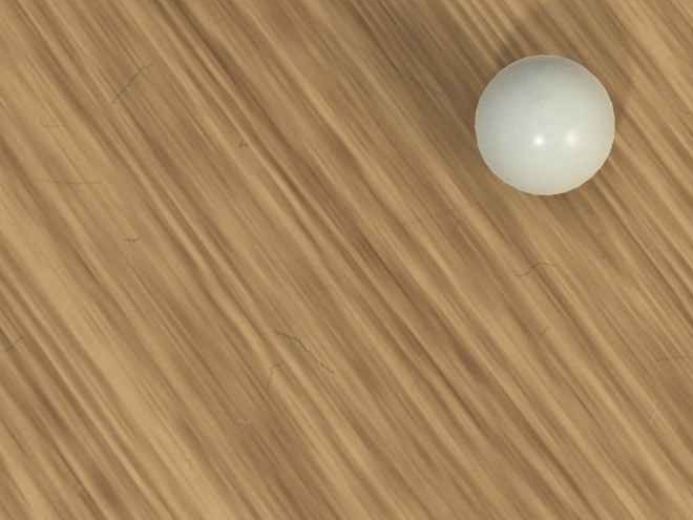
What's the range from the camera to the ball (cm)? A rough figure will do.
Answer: 100 centimeters
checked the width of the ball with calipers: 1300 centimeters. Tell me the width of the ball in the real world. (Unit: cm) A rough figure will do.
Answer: 1300 centimeters can't be right. It looks like about 4 centimeters.
